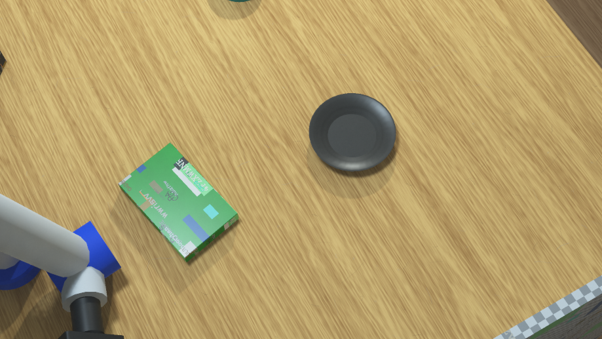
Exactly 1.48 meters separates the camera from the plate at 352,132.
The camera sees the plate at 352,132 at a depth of 1.48 meters.
